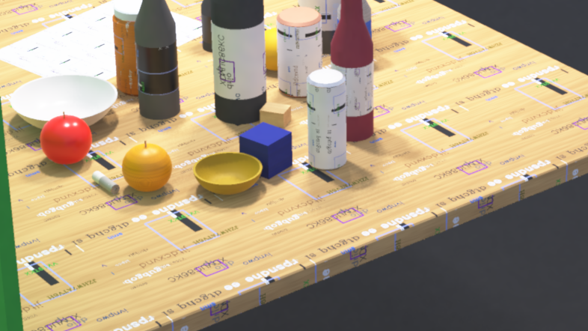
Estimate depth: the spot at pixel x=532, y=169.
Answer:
277 cm or so.
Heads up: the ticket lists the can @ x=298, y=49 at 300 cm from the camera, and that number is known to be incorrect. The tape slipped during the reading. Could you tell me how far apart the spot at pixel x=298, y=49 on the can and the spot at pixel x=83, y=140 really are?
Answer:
I get 36 cm.
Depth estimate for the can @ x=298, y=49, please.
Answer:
About 293 cm.
